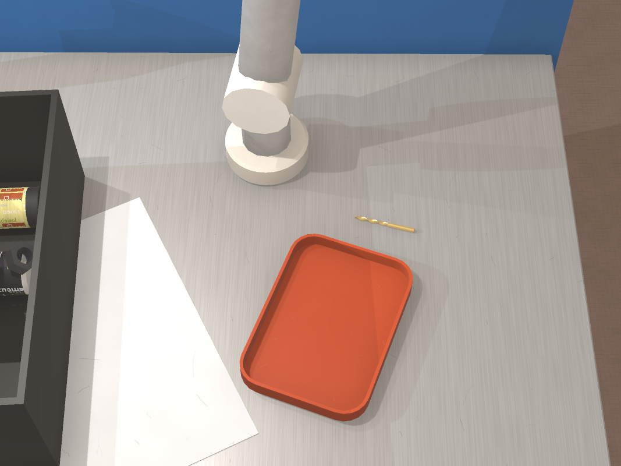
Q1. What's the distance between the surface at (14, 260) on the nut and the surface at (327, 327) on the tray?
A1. 372 mm

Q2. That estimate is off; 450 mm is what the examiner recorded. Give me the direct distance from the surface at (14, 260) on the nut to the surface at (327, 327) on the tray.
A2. 450 mm

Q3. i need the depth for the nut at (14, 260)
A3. 1479 mm

